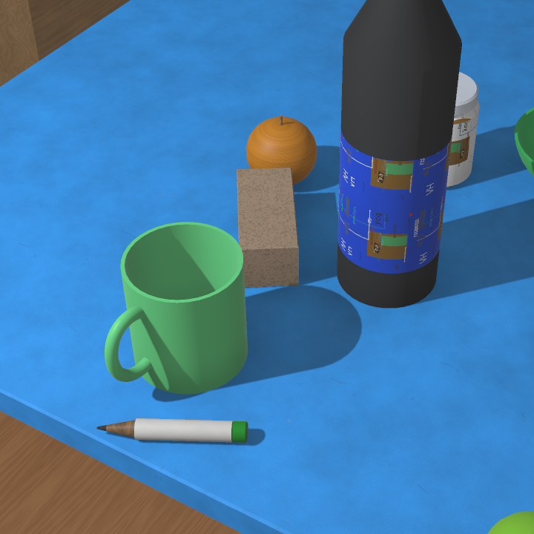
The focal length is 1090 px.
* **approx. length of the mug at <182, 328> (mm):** 133
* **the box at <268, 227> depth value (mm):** 932
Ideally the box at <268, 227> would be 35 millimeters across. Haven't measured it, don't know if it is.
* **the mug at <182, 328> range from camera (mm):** 800
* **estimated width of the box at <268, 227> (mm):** 49
